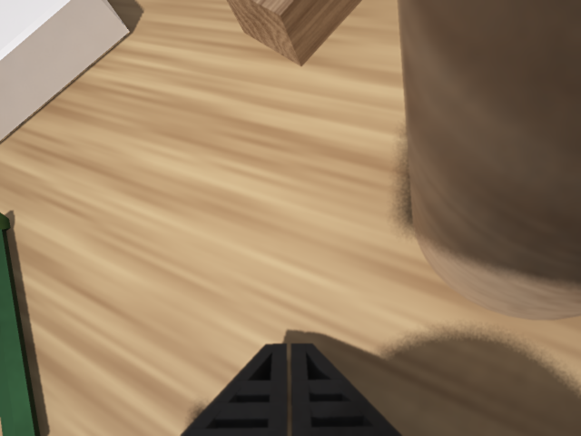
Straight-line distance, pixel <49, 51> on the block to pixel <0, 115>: 32mm.
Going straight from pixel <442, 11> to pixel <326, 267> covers 77mm.
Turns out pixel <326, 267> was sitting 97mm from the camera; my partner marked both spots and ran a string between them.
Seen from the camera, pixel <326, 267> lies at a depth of 97mm.
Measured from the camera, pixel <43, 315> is 120mm away.
